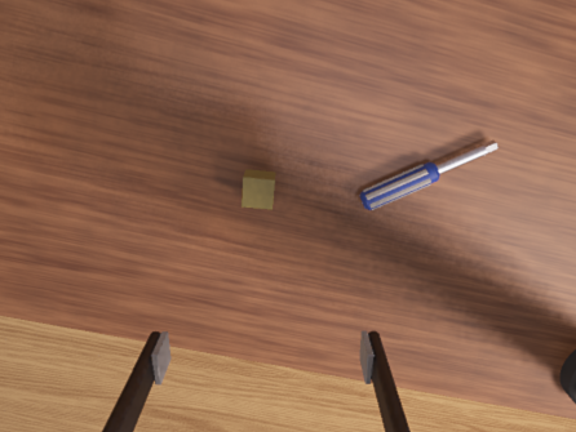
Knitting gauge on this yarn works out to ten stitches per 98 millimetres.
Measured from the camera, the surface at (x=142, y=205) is 402 millimetres away.
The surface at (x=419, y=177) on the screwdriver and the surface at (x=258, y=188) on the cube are 140 millimetres apart.
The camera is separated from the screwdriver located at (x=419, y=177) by 376 millimetres.
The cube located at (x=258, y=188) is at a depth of 369 millimetres.
